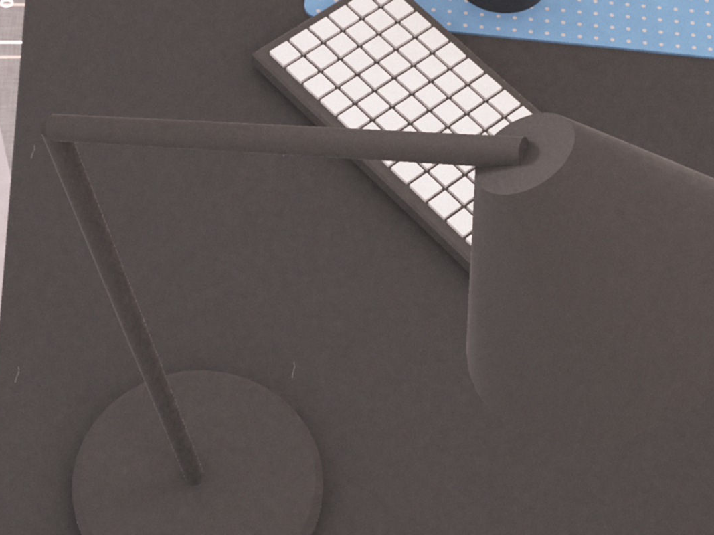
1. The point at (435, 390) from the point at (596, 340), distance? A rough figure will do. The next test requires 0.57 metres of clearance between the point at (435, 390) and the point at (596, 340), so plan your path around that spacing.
0.43 metres.
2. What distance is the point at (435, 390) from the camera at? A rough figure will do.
0.97 metres.
